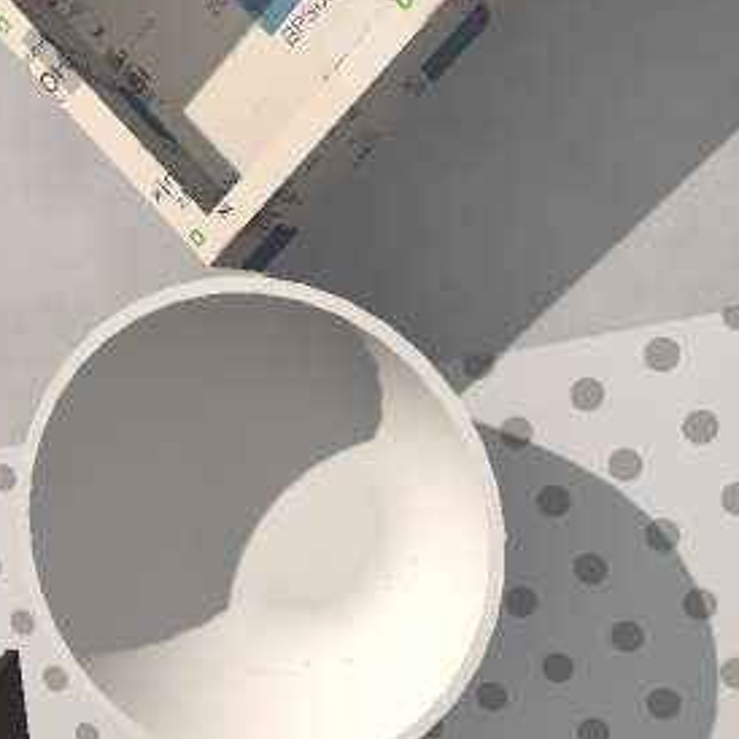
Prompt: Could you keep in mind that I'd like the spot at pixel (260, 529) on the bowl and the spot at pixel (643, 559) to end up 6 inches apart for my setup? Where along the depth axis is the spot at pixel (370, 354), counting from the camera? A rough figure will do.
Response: 8 inches.

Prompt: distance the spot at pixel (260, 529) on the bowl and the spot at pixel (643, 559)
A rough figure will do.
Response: Somewhere around 3 inches.

